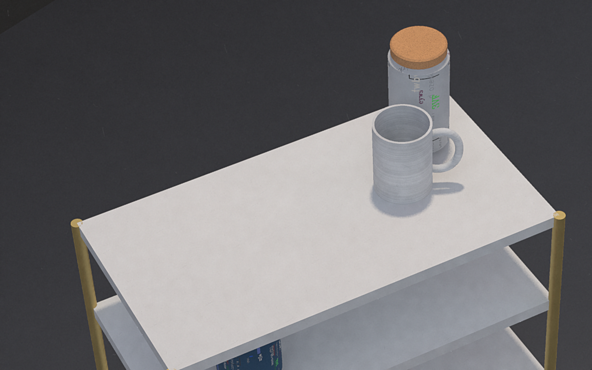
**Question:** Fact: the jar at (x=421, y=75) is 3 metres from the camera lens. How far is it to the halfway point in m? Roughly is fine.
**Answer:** That comes to 1.5 metres.

